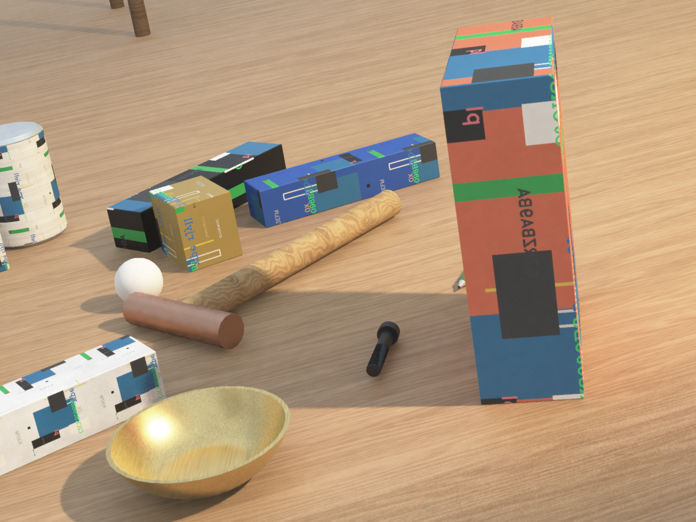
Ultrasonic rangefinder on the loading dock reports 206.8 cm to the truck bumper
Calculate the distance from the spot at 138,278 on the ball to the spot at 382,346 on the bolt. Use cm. The distance is about 24.7 cm.
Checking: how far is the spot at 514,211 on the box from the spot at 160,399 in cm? It's about 28.7 cm.
